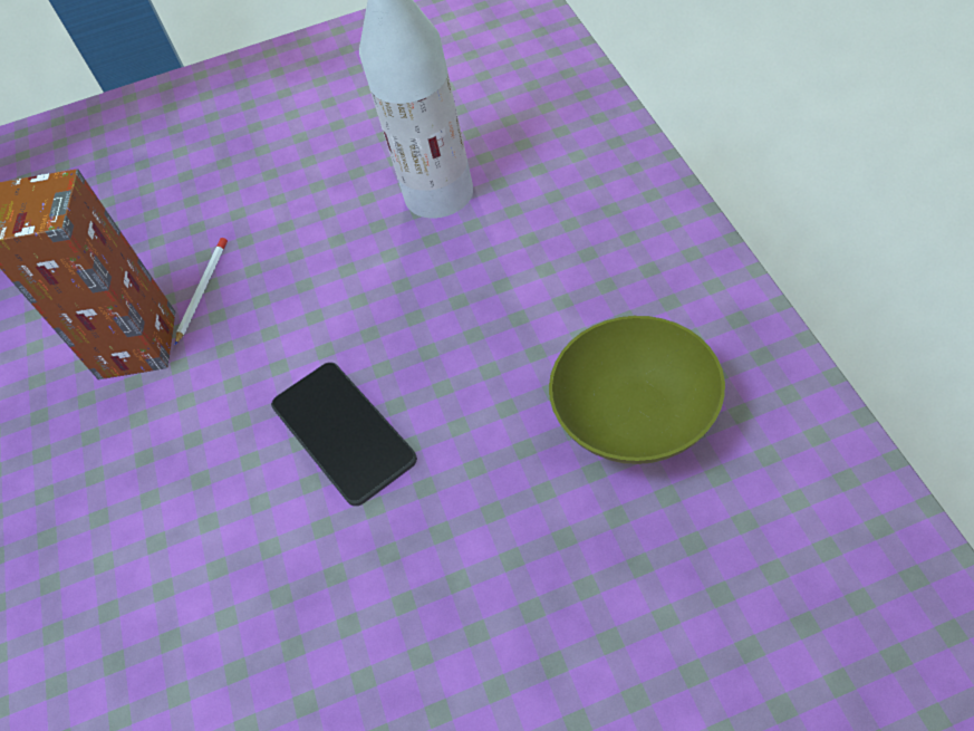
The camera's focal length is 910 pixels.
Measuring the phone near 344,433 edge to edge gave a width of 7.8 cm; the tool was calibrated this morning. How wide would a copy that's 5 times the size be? 39 cm.
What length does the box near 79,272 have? 22.8 cm.
